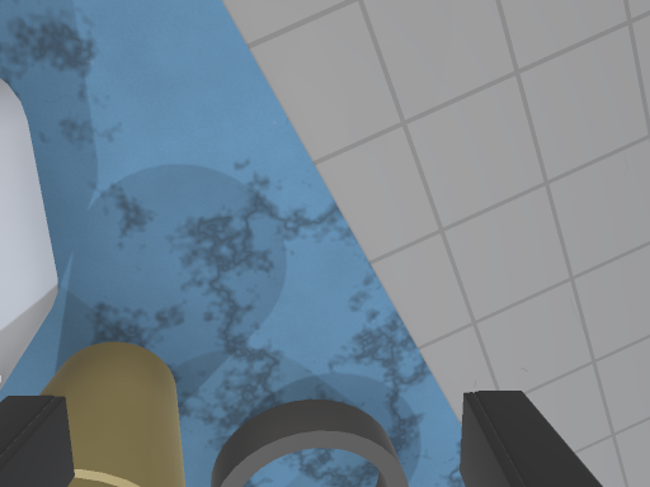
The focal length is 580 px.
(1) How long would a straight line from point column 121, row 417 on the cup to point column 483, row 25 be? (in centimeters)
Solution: I get 20 cm.
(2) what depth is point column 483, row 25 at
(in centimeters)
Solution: I'd estimate 23.2 cm.
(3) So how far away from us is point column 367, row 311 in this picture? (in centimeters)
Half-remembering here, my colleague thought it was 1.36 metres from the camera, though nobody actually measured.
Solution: It's roughly 26.6 cm from the lens.
